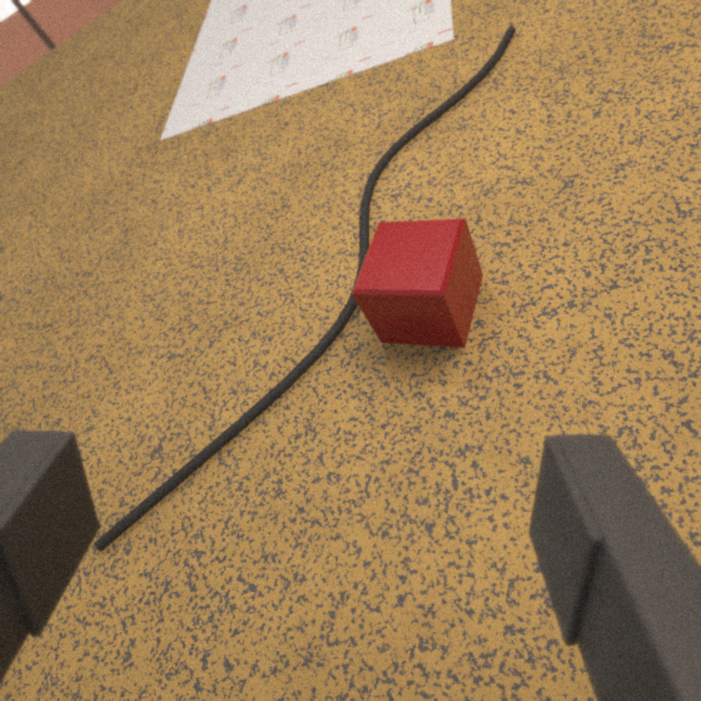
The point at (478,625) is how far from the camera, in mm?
174 mm
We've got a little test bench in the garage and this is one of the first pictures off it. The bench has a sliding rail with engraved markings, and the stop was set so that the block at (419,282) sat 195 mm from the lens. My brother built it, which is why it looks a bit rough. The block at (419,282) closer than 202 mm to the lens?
Yep
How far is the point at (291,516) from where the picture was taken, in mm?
204 mm
